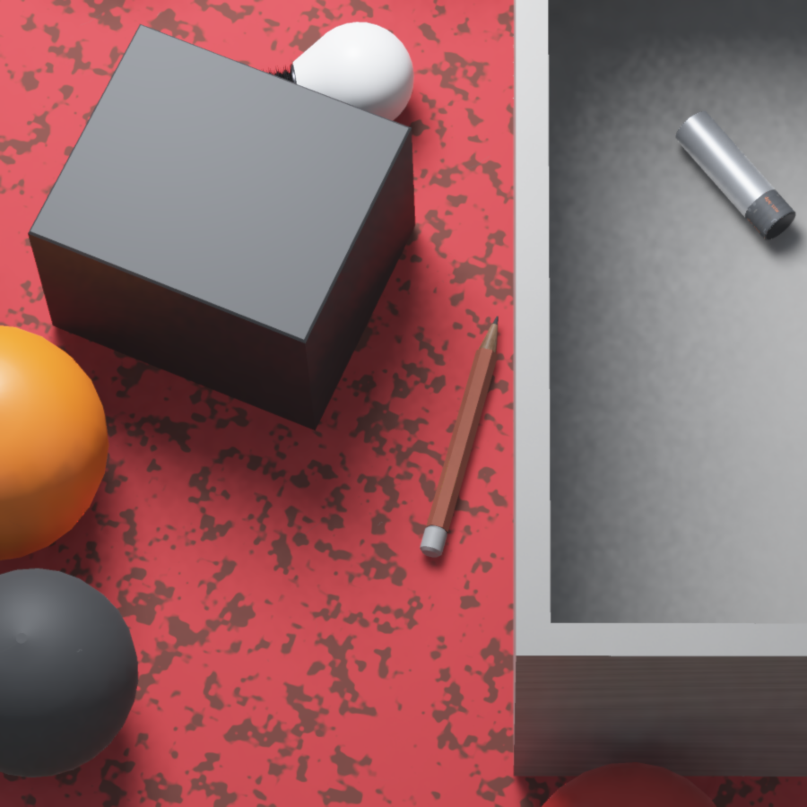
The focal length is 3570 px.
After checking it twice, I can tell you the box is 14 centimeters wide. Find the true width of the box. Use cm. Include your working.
True size = 14.0 cm (from the question)
Answer: 14.0 cm
